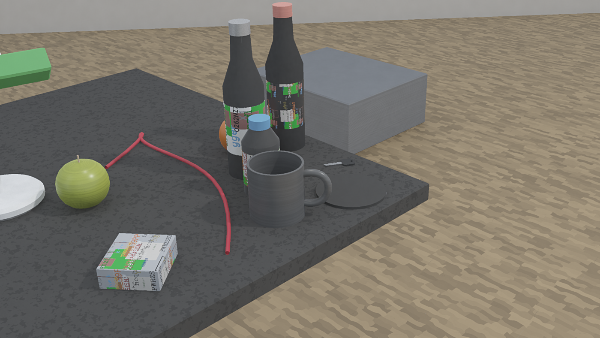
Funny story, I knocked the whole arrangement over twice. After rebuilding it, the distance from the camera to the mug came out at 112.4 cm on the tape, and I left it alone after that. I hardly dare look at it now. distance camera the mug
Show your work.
Depth ≈ 112.4 cm, as given
No estimate is needed, so the answer is 112.4 cm.
